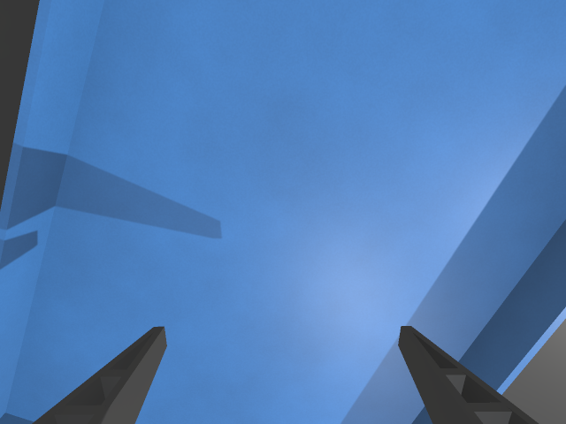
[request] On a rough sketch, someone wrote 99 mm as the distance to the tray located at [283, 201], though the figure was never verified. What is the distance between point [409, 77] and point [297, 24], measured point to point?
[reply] 48 mm
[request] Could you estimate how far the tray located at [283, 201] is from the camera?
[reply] 130 mm
